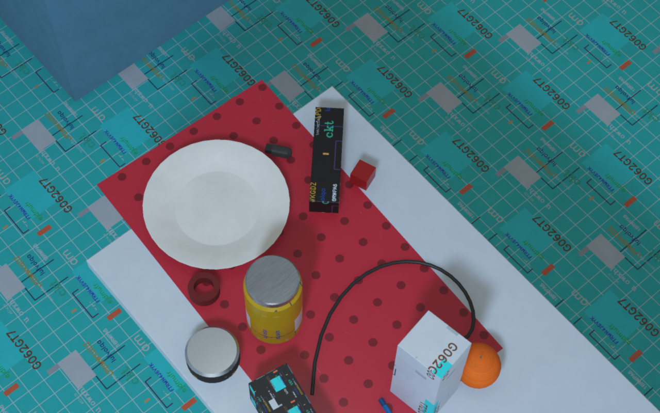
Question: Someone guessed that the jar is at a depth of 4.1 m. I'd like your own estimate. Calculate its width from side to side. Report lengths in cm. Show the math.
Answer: Depth ≈ 190.1 cm
Edge pixels: (245, 300), (302, 298)
Span in the image = sqrt((302 - 245)^2 + (300 - 298)^2) = 57 px
Focal length ≈ 1270 px
True span = depth * span in the image / focal length = 190.1 * 57 / 1270 = 8.5 cm
